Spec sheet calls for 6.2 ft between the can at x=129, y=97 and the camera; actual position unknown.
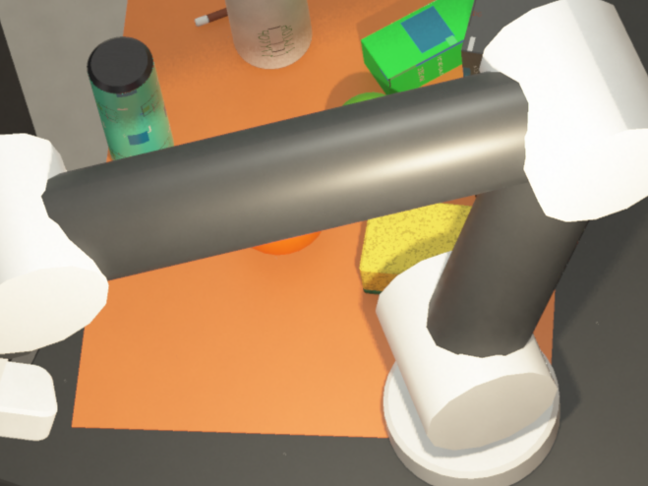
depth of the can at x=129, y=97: Looks like 8.4 ft.
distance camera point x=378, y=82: 8.8 ft or so.
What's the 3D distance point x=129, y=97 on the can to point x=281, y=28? About 0.5 ft.
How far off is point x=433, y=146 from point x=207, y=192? My estimate is 0.5 ft.
